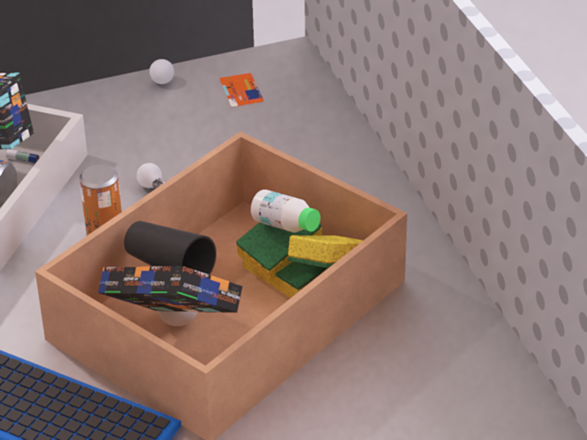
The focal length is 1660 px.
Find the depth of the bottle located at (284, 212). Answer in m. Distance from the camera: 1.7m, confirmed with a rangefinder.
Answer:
No need to estimate: it's 1.7m.
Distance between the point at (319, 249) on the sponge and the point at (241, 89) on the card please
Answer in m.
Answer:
0.4m
